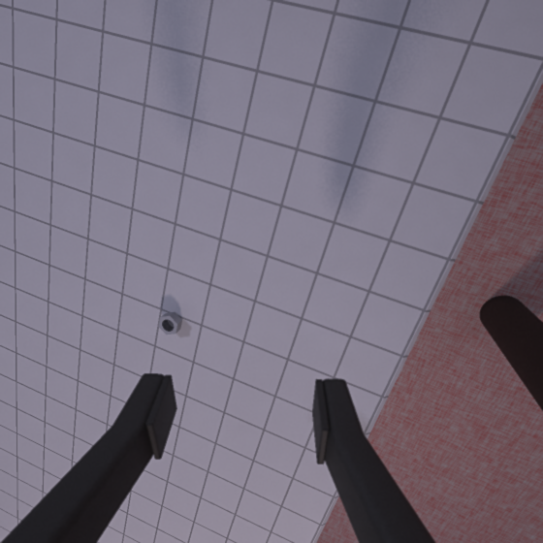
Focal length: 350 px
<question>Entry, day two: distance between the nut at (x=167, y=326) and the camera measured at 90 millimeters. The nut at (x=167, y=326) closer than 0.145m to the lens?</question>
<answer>Yes</answer>
